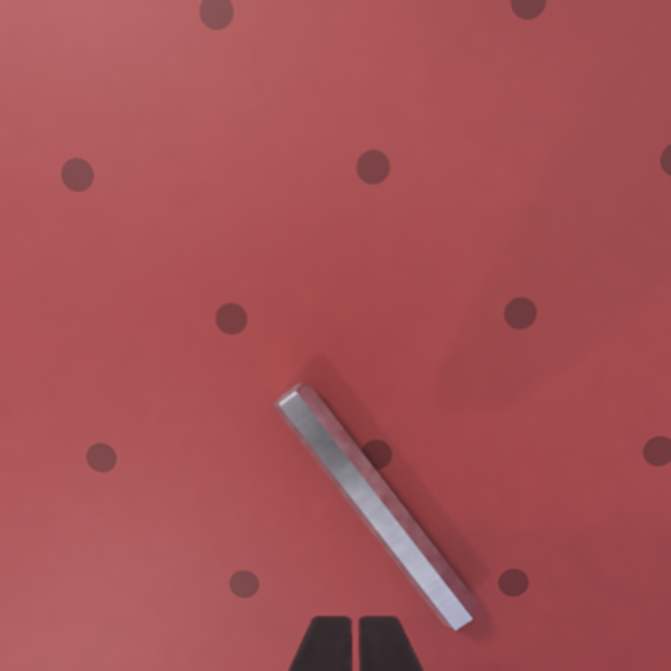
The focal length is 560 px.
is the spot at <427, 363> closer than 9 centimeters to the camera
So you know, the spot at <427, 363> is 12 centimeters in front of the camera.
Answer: nope
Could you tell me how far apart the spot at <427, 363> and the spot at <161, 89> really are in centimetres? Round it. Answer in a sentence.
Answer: I get 8 centimeters.
